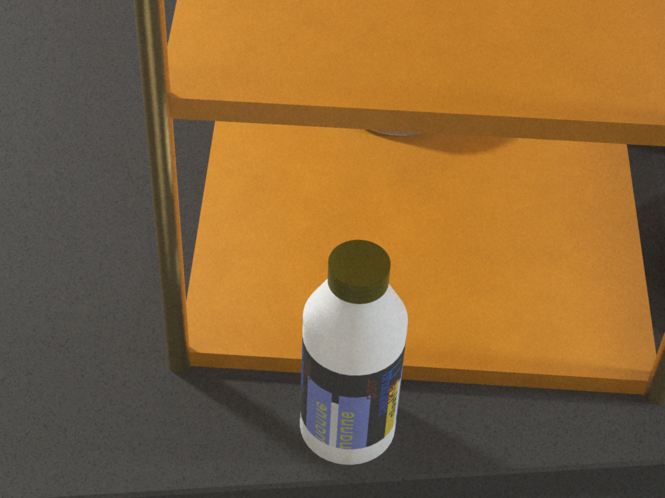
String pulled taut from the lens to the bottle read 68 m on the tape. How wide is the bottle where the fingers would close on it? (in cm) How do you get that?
68 m can't be right, so I'll go by the picture.
Distance from the camera ≈ 67.5 cm
Opposite edges: (302, 350), (403, 354)
Apparent span = sqrt((403 - 302)^2 + (354 - 350)^2) = 101 px
Focal length ≈ 1340 px
Real span = distance from the camera * apparent span / focal length = 67.5 * 101 / 1340 = 5.1 cm
